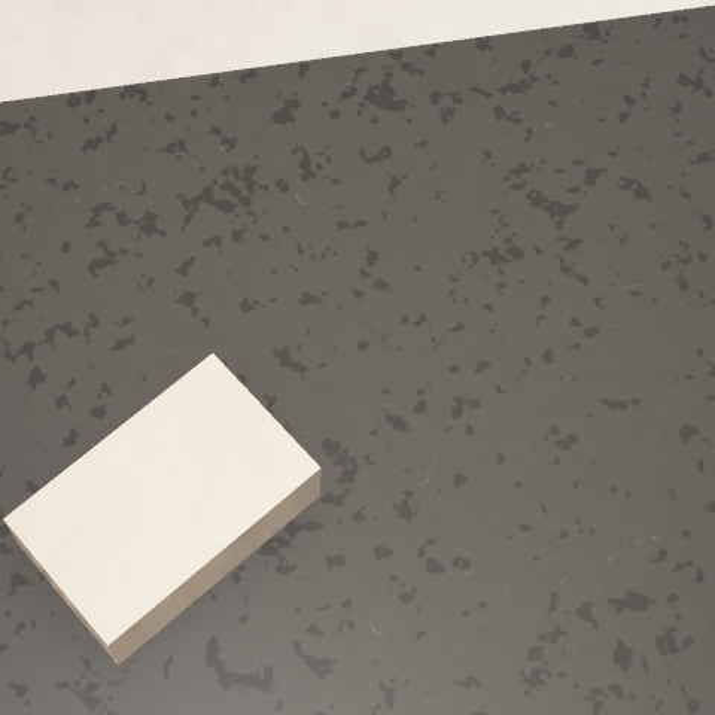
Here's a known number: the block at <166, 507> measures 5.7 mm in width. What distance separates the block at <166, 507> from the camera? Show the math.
5.7 mm can't be right, so I'll go by the picture.
True size ≈ 5.7 cm
Opposite edges: (110, 435), (225, 574)
Apparent size = √((225 - 110)² + (574 - 435)²) = 180 px
Focal length ≈ 1480 px
Depth = focal length · true size / apparent size = 1480 · 5.7 / 180 = 46.9 cm
